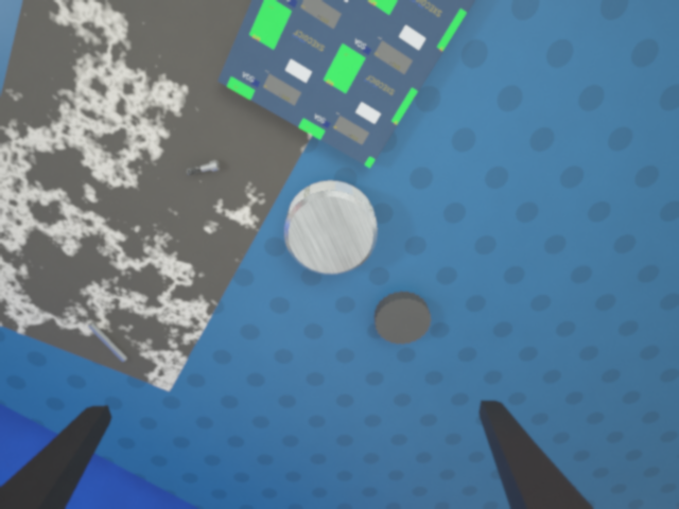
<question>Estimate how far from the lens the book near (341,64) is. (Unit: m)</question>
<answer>Its depth is about 0.355 meters.</answer>
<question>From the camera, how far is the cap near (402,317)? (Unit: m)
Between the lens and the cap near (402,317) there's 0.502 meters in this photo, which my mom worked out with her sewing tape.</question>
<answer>The depth is 0.502 meters.</answer>
